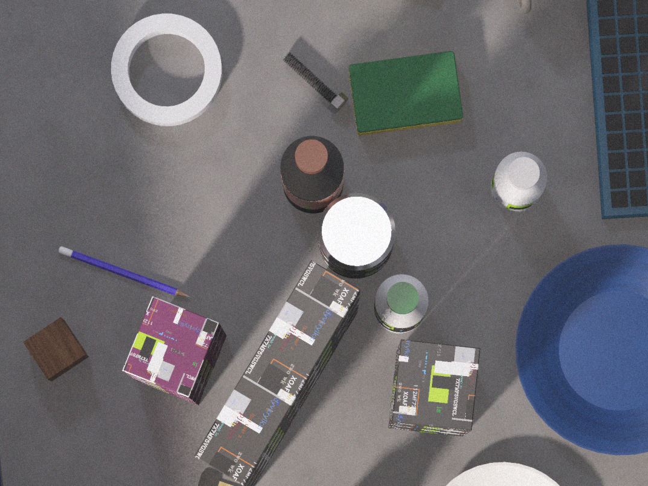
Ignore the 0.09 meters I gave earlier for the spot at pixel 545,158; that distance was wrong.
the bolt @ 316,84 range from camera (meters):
3
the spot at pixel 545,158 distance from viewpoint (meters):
3.01
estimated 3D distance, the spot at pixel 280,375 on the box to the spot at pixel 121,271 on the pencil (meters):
0.36
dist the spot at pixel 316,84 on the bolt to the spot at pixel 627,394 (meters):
0.43
